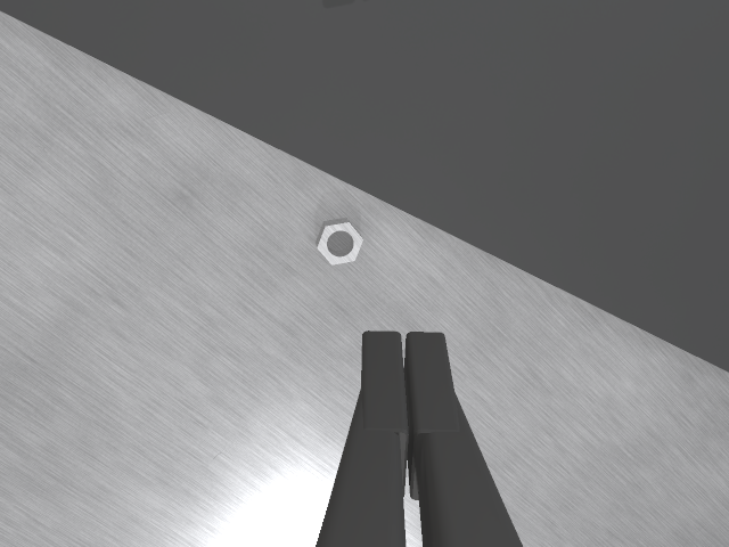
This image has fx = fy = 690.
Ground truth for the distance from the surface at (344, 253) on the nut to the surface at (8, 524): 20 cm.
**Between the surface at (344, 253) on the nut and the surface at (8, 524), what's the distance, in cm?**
20 cm

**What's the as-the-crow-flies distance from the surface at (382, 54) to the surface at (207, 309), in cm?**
12.9 cm

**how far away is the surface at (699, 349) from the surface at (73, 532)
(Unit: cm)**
31.3 cm

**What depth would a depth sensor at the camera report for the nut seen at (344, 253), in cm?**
29.1 cm

